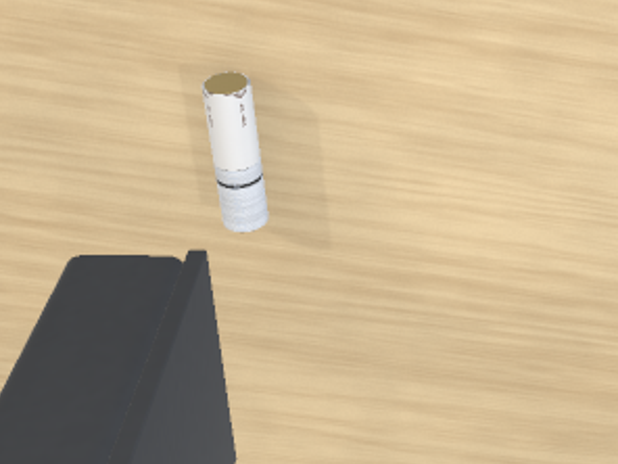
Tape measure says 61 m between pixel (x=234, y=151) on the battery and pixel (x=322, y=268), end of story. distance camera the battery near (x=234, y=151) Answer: 389 mm.
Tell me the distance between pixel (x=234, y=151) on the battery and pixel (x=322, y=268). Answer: That 61 m doesn't fit this picture. I'd estimate 61 mm.
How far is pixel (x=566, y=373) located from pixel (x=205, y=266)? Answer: 387 mm.
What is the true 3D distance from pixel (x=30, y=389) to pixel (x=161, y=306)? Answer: 9 mm.
